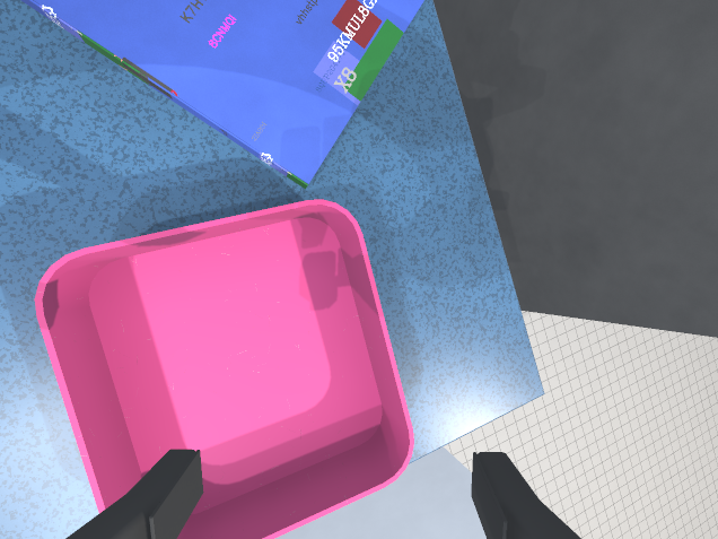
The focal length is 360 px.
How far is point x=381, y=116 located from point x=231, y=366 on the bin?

~0.198 m

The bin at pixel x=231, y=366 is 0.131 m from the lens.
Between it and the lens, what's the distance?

0.131 m

